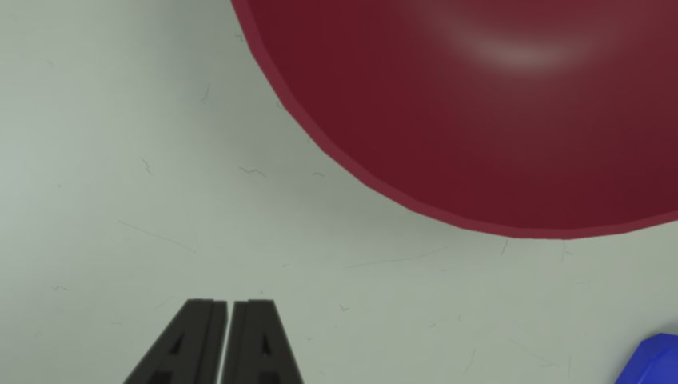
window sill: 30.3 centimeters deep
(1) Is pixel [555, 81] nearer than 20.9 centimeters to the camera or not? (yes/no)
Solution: Yes
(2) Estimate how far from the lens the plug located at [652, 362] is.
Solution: 22.9 centimeters
